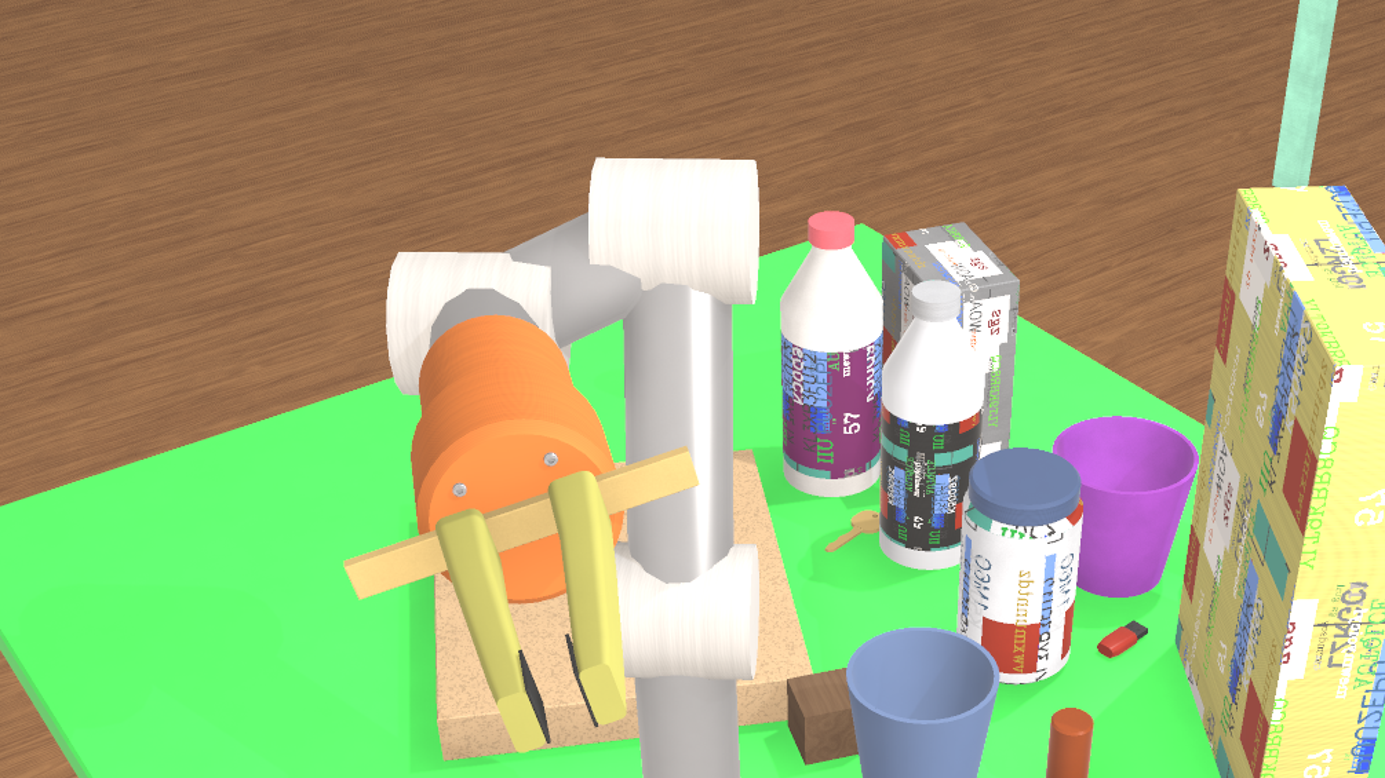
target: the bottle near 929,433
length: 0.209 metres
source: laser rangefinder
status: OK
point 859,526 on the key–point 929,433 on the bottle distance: 0.13 metres
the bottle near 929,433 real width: 0.068 metres
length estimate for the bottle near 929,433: 0.209 metres
